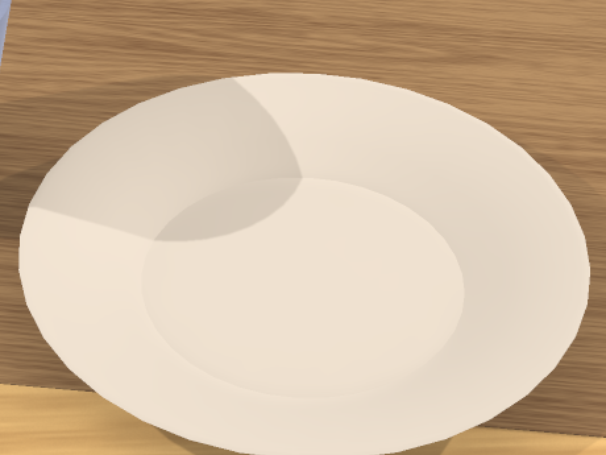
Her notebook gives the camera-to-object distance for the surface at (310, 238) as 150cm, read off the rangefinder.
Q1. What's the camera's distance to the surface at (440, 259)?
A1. The camera is 149.3cm from the surface at (440, 259).

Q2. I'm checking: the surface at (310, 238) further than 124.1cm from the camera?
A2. yes

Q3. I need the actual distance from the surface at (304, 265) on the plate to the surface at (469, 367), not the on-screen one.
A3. It comes to 10.4cm.

